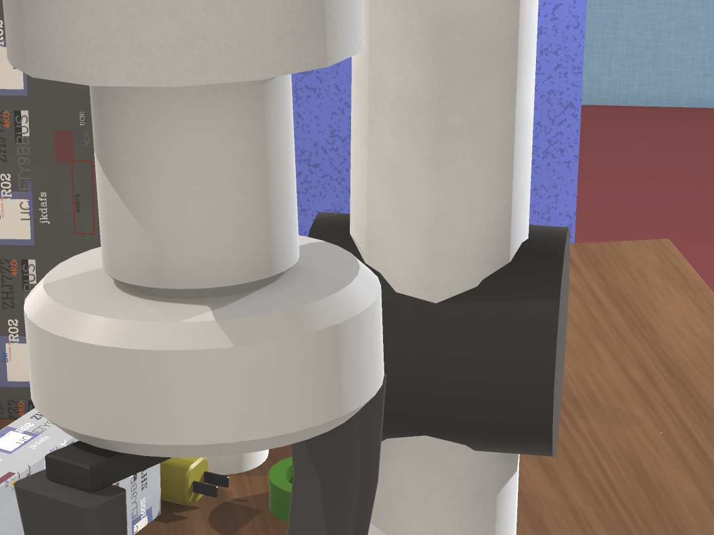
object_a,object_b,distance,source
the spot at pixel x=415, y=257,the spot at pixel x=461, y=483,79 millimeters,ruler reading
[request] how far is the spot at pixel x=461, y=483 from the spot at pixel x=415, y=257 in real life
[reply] It's 79 millimeters, as stated.
